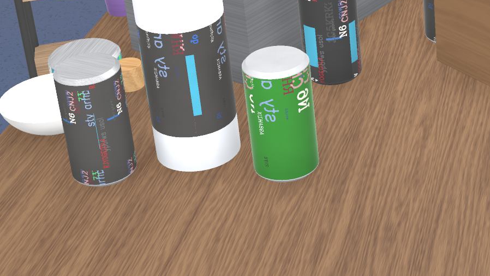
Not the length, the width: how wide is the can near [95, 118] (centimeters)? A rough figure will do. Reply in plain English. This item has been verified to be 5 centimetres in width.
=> The can near [95, 118] measures 5 centimetres across.
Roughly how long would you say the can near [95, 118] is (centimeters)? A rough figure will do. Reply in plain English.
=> The longest visible dimension of the can near [95, 118] is 10 centimetres.
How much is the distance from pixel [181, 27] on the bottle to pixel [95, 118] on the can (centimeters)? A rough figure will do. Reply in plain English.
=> The direct distance between pixel [181, 27] on the bottle and pixel [95, 118] on the can works out to 10 centimetres.
